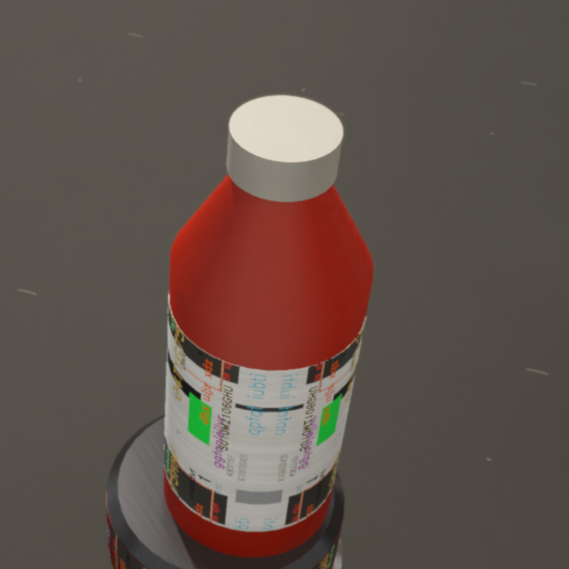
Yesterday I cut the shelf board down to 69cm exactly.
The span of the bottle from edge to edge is 5.7cm.
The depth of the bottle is 32.6cm.
